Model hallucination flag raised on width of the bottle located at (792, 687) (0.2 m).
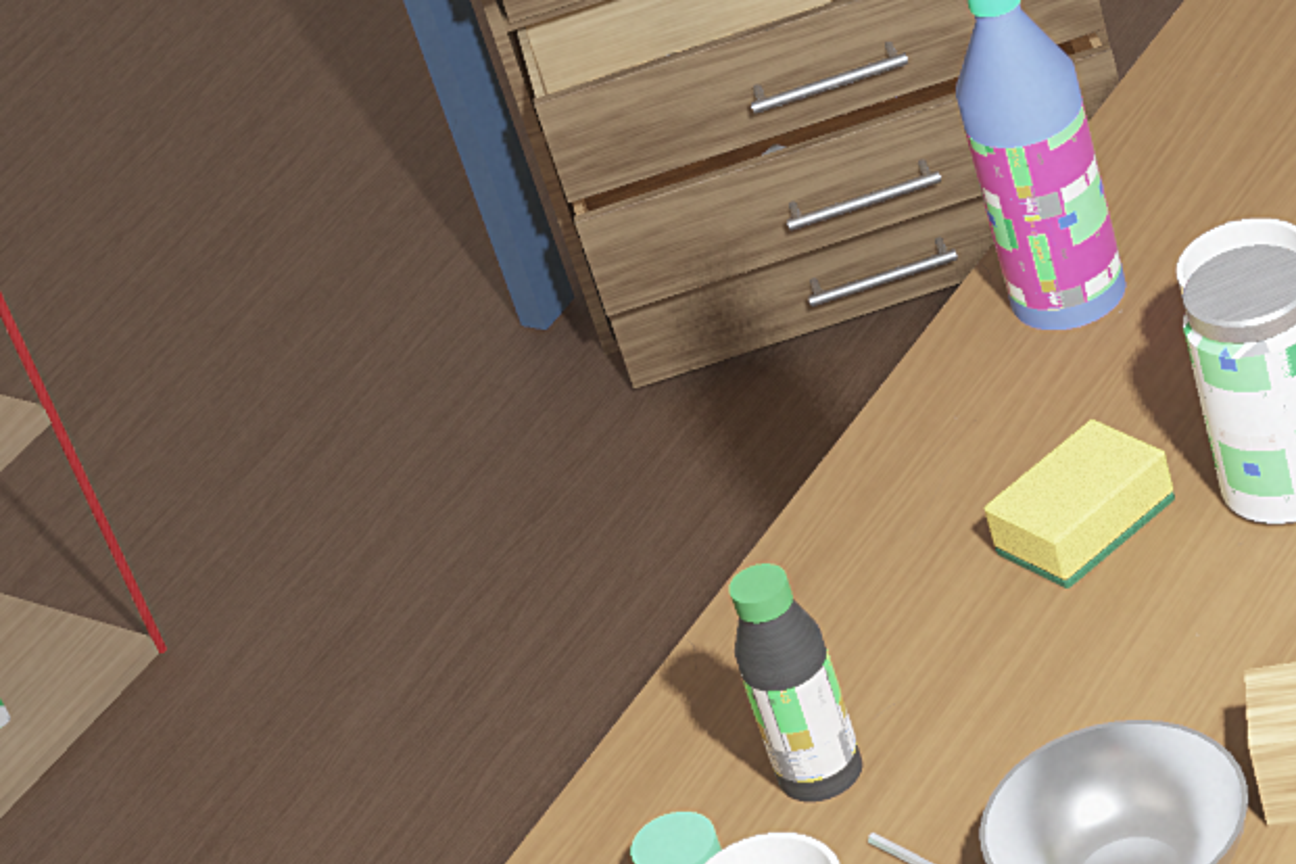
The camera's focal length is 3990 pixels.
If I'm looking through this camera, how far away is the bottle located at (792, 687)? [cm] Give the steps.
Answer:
Actual size ~ 4.5 cm
Opposite edges: (748, 696), (831, 668)
Size in the image = sqrt((831 - 748)**2 + (696 - 668)**2) = 88 px
Depth = focal length * actual size / size in the image = 3990 * 4.5 / 88 = 204.0 cm
